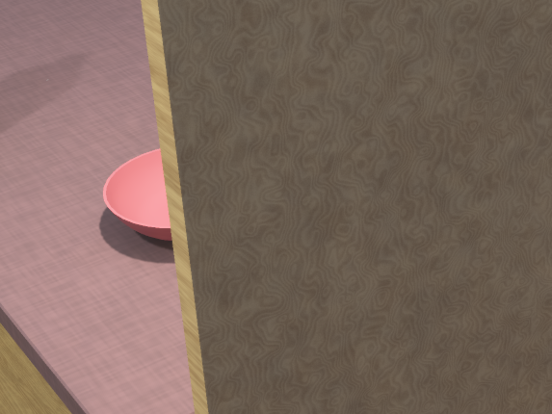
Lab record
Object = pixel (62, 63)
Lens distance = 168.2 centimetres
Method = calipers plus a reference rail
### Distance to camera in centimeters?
It's 168.2 centimetres.

